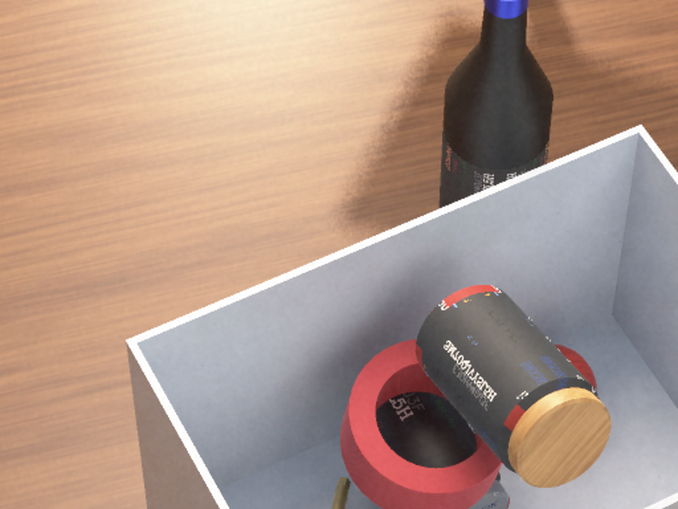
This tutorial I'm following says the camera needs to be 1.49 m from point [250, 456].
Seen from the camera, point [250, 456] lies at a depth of 1.77 m.
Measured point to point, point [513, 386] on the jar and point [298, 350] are 0.19 m apart.
